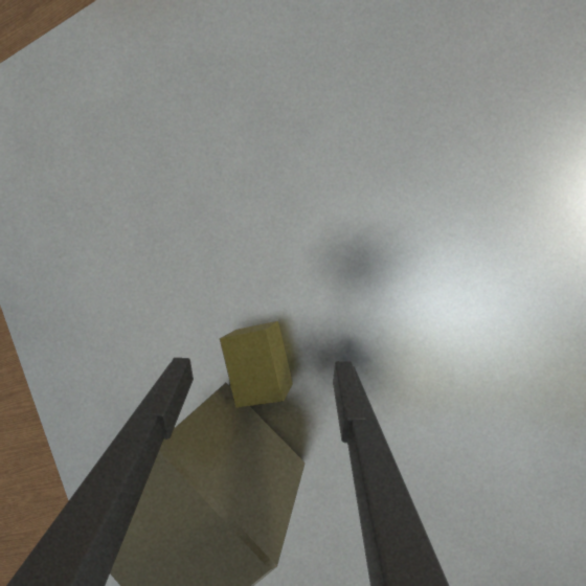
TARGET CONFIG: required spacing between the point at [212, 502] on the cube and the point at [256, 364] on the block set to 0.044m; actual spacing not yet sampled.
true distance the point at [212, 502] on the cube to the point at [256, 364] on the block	0.051m
